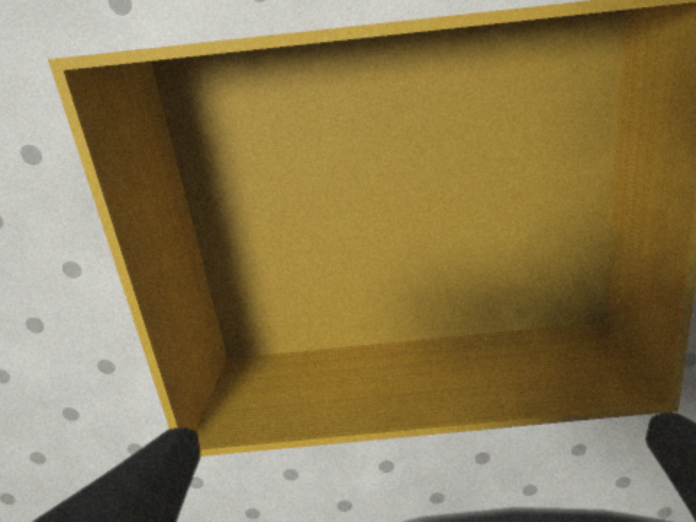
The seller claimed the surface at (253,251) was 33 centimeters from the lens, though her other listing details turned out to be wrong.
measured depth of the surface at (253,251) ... 23 centimeters
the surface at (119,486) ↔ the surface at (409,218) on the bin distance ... 16 centimeters
